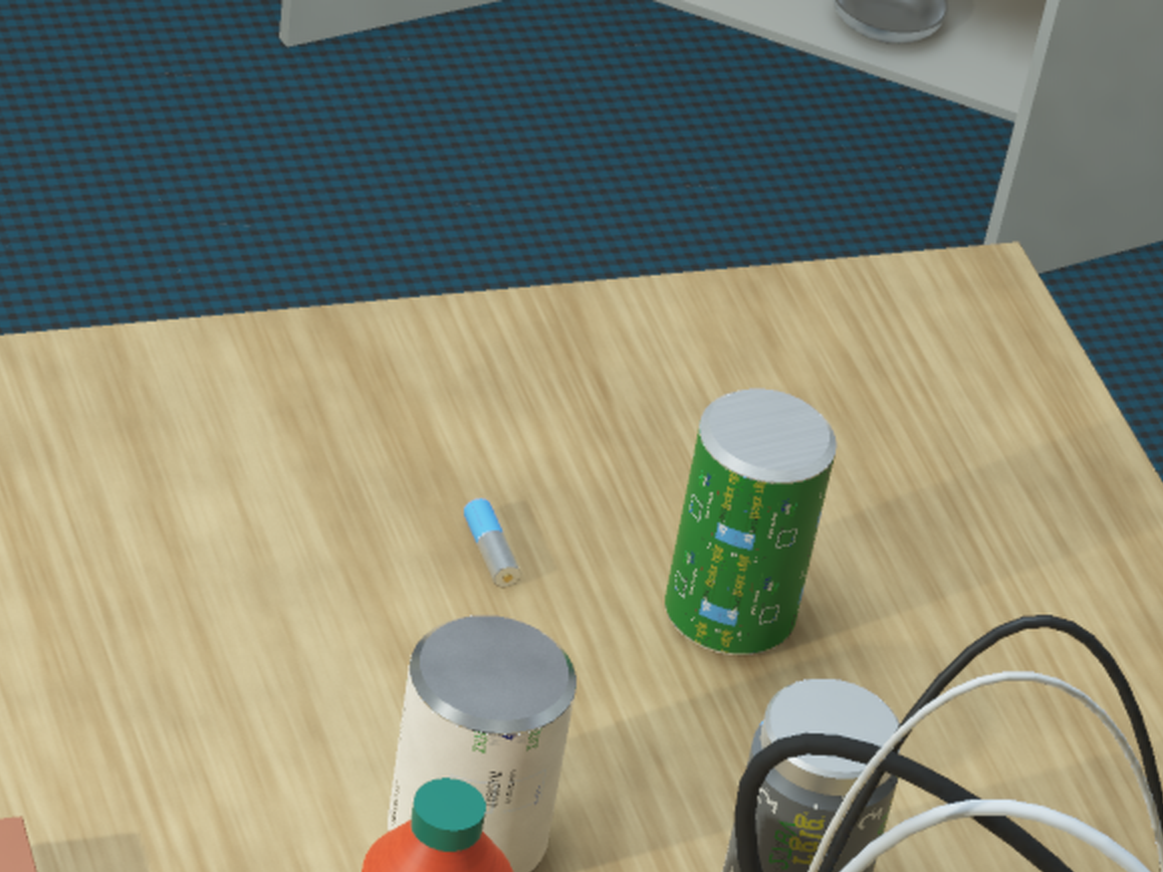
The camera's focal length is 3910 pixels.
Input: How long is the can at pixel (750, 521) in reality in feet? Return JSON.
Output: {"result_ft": 0.4}
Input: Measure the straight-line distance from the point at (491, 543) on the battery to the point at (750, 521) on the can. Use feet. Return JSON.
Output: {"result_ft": 0.5}
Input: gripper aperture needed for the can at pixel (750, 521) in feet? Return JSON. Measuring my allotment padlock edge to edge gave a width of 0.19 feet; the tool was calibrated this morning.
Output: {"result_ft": 0.2}
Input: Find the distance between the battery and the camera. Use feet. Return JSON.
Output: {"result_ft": 6.3}
